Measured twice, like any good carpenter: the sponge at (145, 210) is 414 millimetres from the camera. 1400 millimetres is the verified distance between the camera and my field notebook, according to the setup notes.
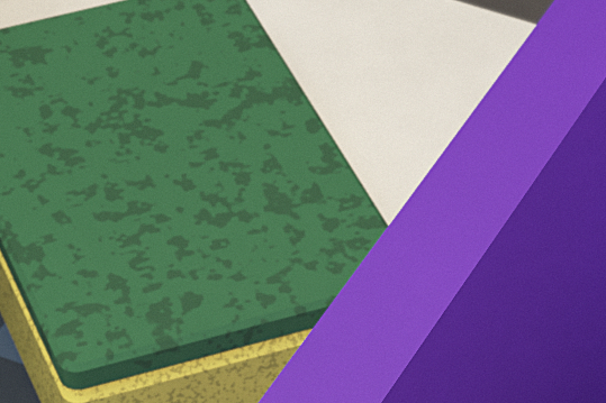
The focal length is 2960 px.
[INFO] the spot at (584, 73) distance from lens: 311 millimetres.
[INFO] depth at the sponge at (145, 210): 414 millimetres.
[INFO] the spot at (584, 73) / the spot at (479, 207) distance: 25 millimetres.
